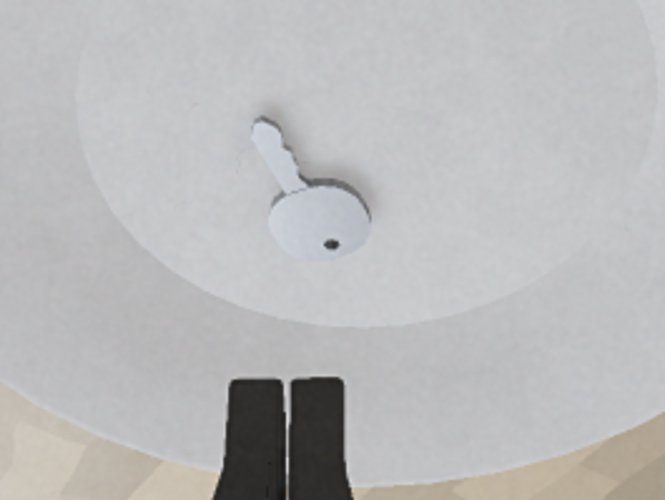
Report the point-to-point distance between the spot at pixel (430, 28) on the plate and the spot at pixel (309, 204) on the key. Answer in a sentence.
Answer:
My estimate is 0.055 metres.
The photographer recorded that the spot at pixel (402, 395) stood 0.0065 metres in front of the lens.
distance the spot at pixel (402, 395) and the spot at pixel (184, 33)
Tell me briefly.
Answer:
Close to 0.128 metres.
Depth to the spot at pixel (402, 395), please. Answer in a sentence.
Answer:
Roughly 0.333 metres. The 0.0065 metres figure must have the wrong number or unit.
